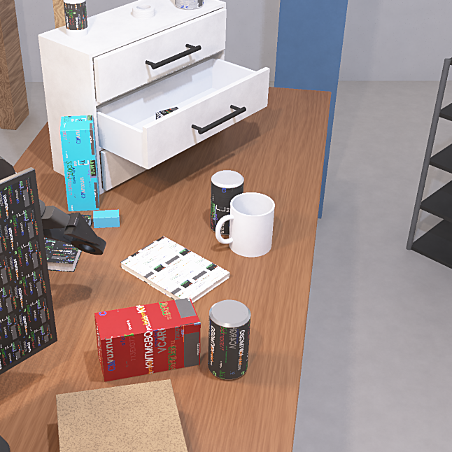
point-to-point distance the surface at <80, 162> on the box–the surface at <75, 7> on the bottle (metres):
0.32
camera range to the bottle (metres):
1.59
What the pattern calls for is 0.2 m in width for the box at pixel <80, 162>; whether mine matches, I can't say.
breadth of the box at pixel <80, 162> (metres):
0.07
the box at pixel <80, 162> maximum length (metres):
0.21
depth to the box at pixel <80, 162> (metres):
1.61
